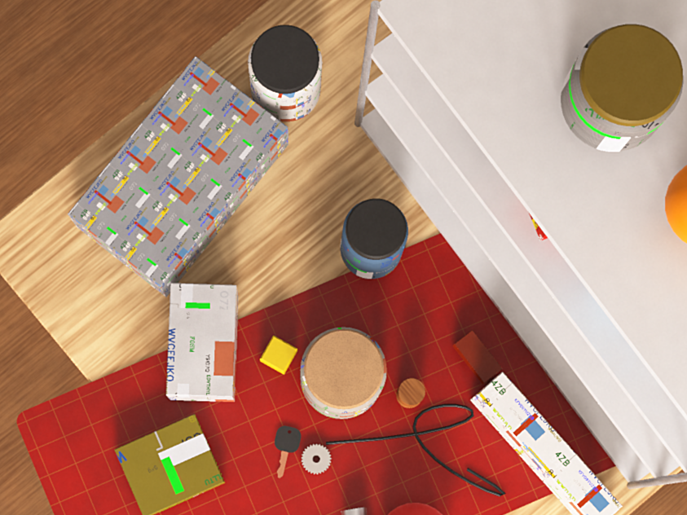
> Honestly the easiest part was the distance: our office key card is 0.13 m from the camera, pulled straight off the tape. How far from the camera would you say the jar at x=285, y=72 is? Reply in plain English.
I'd estimate 2.15 m.
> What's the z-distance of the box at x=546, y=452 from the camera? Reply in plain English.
The box at x=546, y=452 sits about 2.16 m away.
